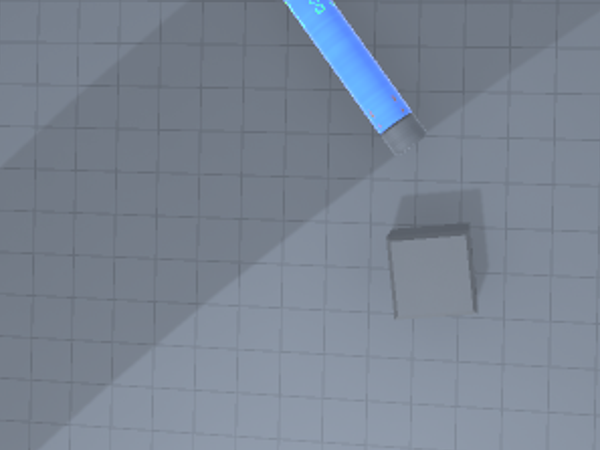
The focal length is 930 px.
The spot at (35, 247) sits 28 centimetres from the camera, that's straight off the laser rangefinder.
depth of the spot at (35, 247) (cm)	28
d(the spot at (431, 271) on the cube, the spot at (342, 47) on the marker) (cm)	6.4
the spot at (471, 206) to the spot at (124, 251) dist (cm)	10.1
